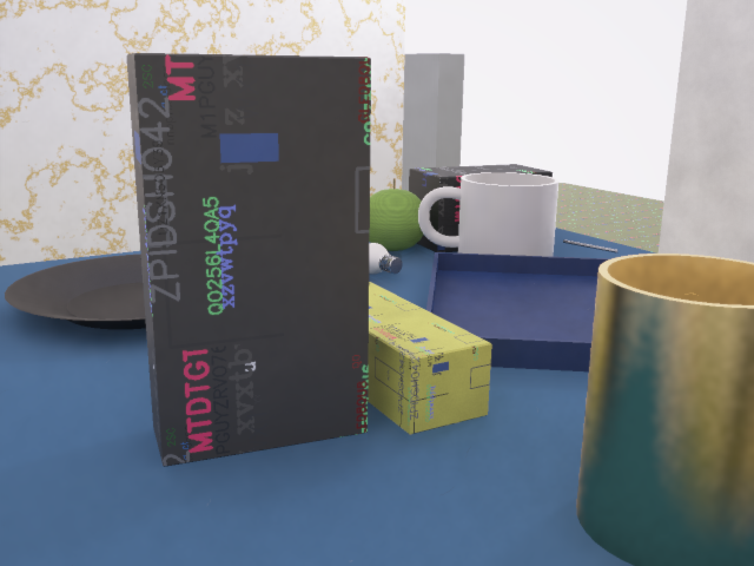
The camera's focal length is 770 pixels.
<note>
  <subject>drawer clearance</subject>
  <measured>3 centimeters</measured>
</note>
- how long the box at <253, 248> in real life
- 17.1 centimeters.
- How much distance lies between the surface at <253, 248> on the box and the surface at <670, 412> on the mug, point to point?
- 17.3 centimeters.
